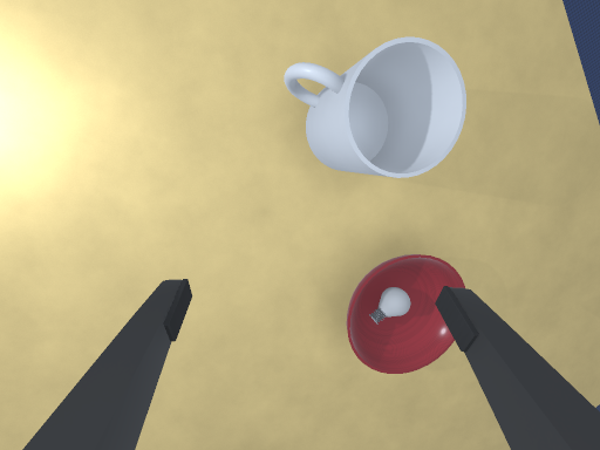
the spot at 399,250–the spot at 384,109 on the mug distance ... 154 millimeters
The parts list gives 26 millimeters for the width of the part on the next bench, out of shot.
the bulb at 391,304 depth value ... 294 millimeters
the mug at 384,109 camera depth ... 264 millimeters
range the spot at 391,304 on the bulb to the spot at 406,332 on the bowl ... 67 millimeters
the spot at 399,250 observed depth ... 314 millimeters
